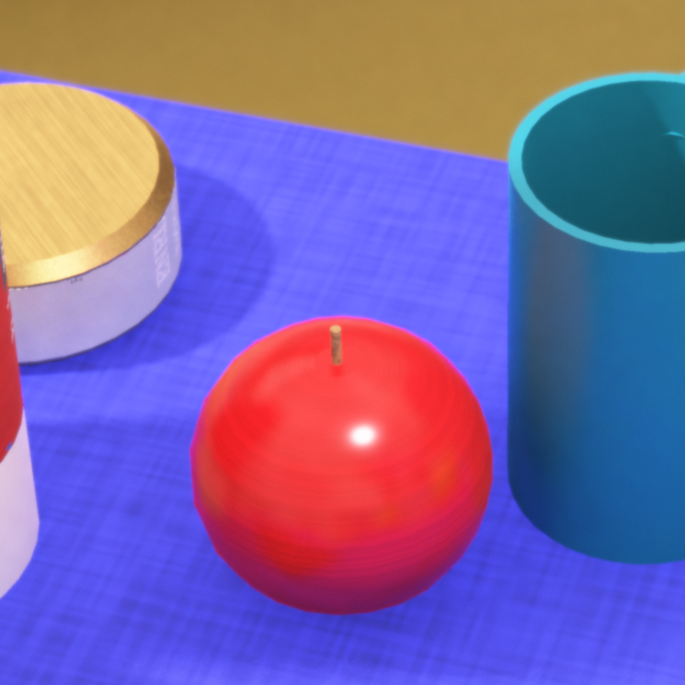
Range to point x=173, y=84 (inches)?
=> 91.3 inches
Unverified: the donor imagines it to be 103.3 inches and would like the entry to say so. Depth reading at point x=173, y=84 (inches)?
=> 91.3 inches
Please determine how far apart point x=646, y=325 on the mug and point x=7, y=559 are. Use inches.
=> 6.6 inches
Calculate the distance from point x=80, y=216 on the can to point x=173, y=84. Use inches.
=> 58.2 inches
